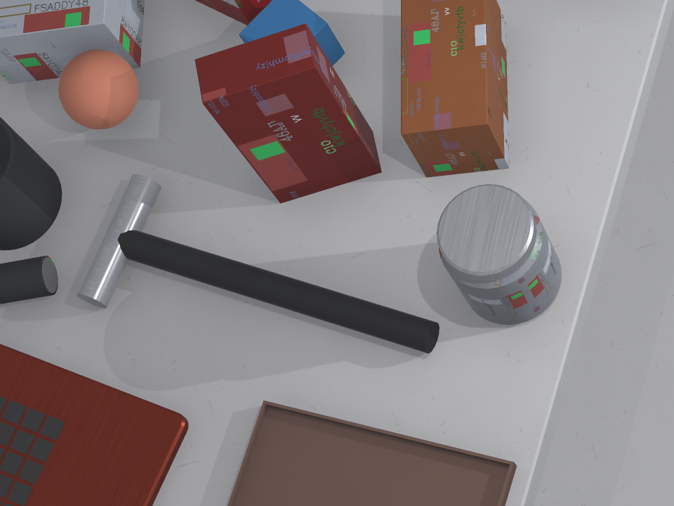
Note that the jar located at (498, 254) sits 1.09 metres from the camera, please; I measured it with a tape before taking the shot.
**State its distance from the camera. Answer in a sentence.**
No need to estimate: it's 1.09 metres.

